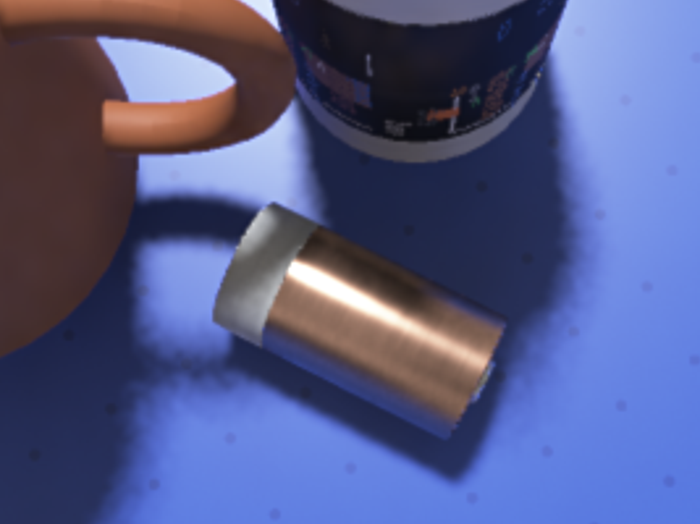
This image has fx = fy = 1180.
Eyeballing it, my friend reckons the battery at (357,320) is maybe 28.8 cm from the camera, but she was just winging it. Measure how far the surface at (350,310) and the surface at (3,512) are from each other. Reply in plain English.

It's about 8.2 cm.

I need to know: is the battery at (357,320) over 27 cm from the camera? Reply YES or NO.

NO

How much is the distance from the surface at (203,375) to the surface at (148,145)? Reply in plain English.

Roughly 4.9 cm in a straight line.

